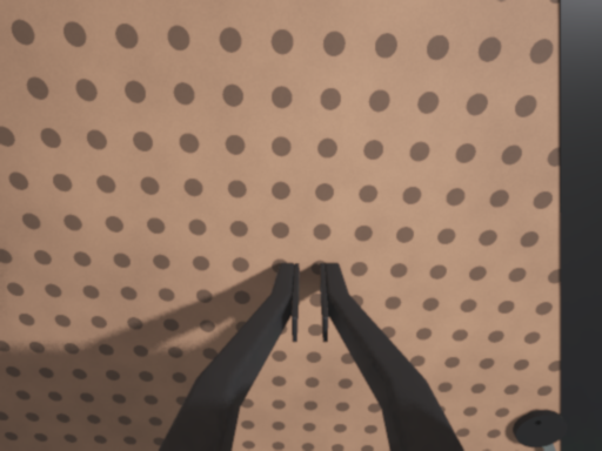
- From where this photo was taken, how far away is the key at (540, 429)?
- 19 centimetres
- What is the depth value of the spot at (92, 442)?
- 20 centimetres
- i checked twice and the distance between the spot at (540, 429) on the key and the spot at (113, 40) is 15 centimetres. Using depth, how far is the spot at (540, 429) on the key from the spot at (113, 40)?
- 15 centimetres
